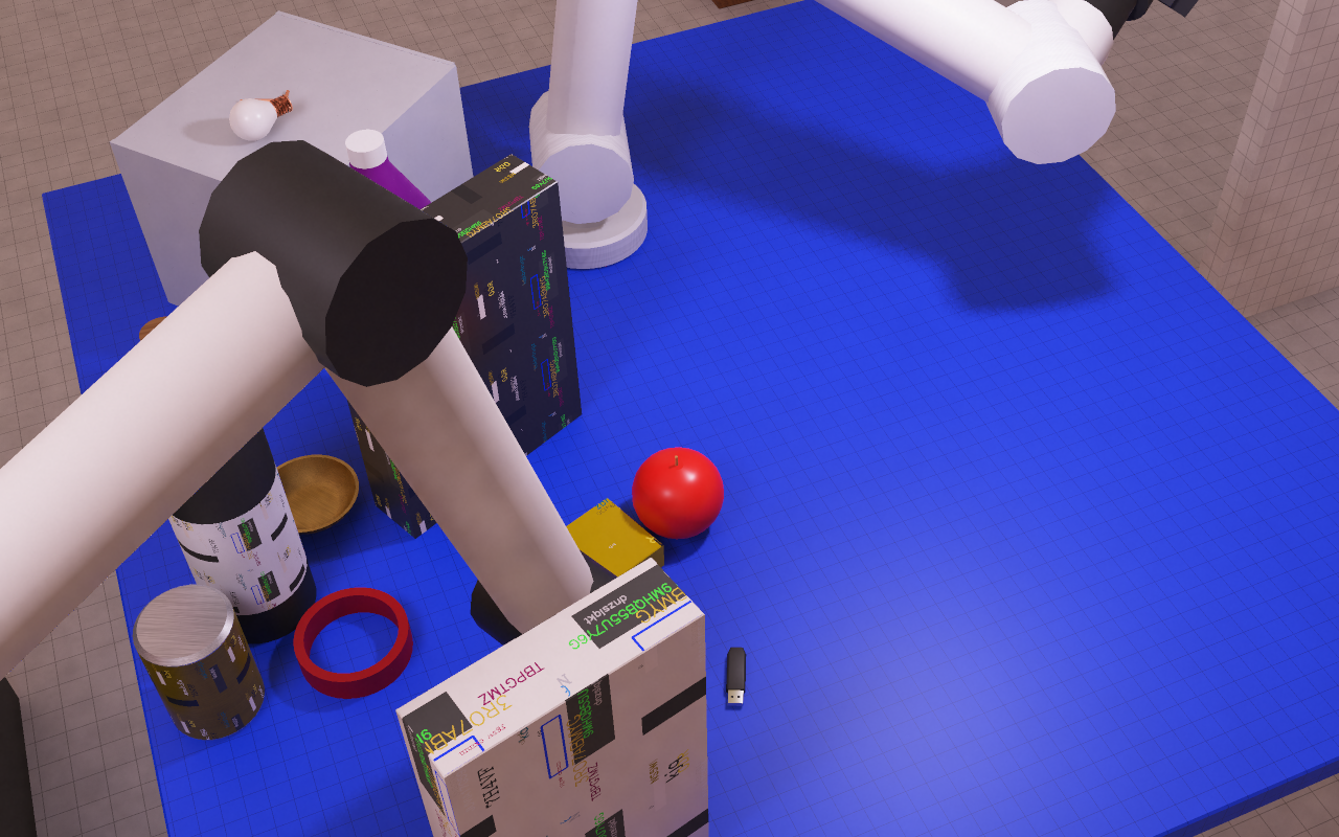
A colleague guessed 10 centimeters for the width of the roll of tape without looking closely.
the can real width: 7.1 centimeters
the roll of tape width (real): 8.9 centimeters
